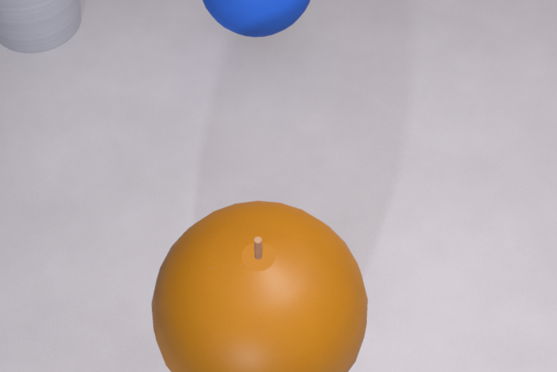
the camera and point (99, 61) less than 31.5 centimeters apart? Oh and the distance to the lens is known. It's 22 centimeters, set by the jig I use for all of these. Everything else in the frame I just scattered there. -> Yes
